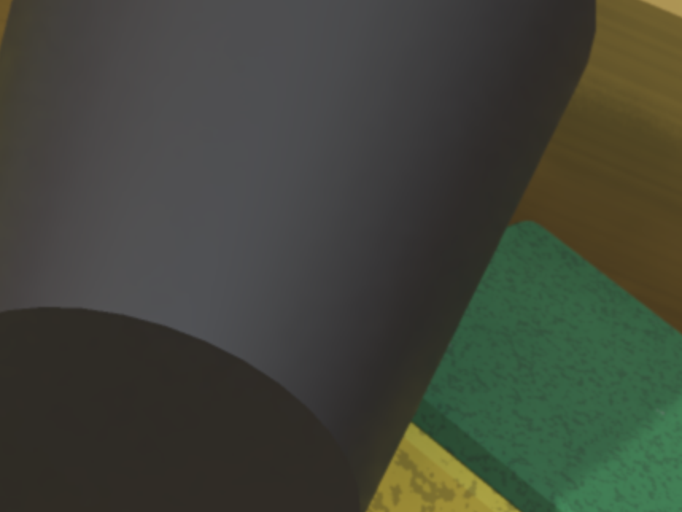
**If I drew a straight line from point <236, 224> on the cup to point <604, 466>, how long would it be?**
0.092 m

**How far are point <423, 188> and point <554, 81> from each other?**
0.037 m

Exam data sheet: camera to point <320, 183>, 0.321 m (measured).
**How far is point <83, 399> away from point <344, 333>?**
0.032 m

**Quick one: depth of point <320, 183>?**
0.321 m

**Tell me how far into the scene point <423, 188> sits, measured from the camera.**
0.332 m

